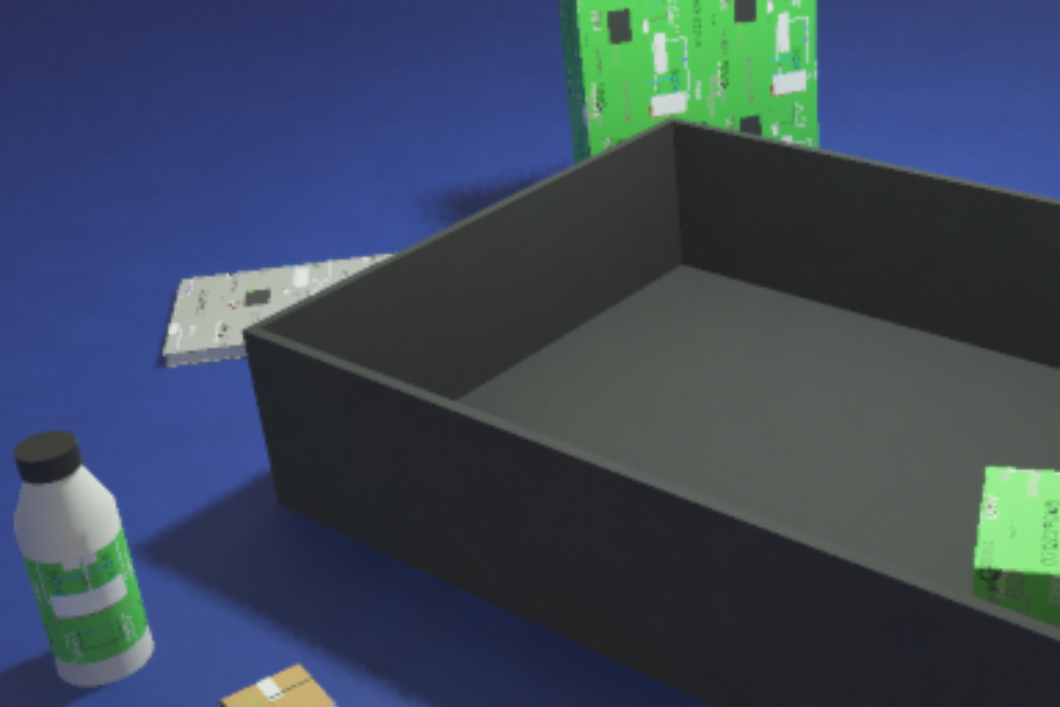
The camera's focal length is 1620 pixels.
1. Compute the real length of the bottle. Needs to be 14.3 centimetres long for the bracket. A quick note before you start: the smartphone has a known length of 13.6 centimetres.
13.6 centimetres
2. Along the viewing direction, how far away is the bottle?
81 centimetres
